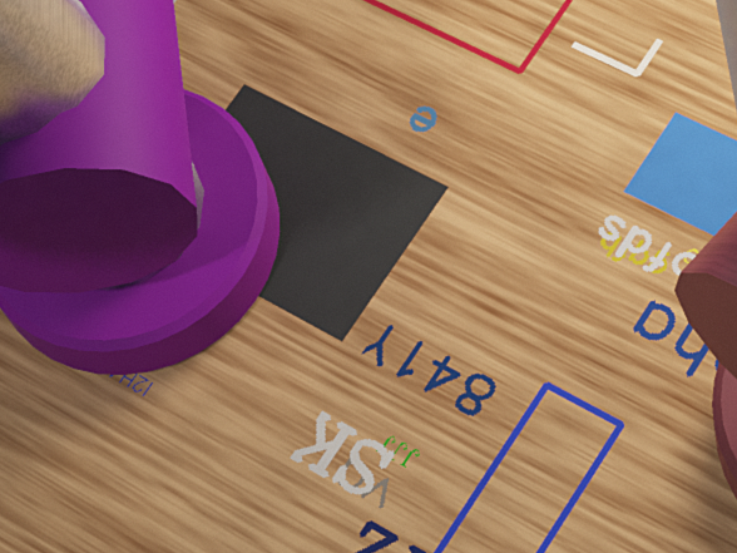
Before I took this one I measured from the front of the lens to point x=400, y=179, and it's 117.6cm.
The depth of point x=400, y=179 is 117.6cm.
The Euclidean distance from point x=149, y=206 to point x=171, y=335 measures 10.9cm.
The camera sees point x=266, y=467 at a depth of 112cm.
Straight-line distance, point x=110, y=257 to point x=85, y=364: 9.5cm.
